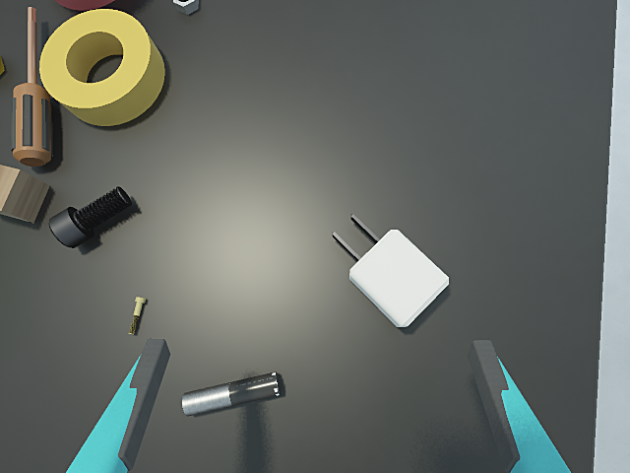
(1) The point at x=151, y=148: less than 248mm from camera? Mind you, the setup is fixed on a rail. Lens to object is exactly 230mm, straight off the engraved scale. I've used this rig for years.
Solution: Yes
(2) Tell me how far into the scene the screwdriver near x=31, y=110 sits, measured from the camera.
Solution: 222mm
